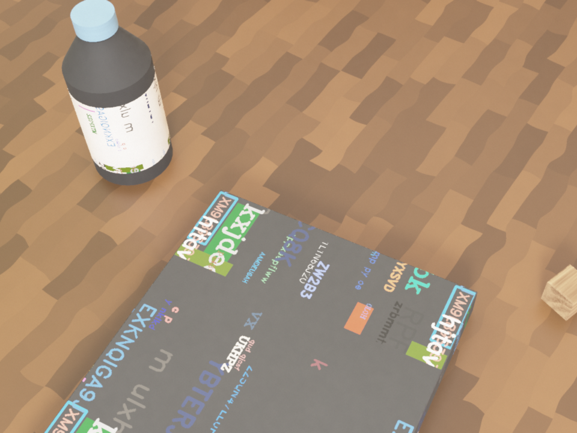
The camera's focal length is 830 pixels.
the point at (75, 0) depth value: 0.81 m
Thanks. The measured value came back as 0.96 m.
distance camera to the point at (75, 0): 0.96 m
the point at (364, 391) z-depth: 0.62 m
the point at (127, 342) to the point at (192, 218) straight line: 0.15 m
